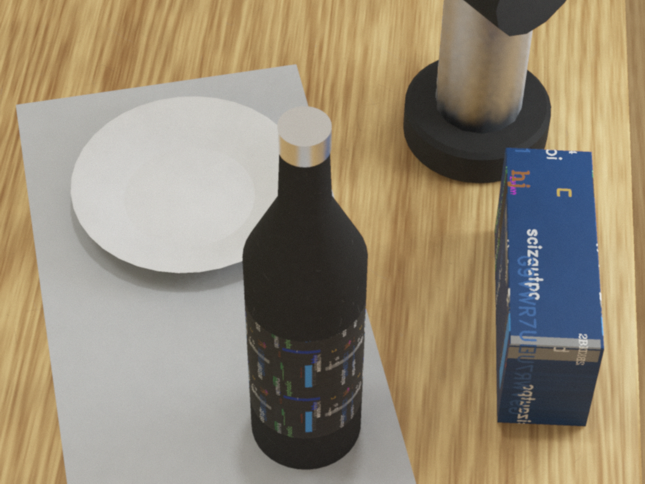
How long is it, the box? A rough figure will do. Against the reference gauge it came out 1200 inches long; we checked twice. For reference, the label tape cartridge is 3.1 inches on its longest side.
It looks closer to 8 inches, so I'd double-check that 1200 inches.
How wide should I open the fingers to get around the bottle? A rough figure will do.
I'd put it at 3 inches.
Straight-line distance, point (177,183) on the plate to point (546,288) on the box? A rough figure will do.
Approximately 13 inches.
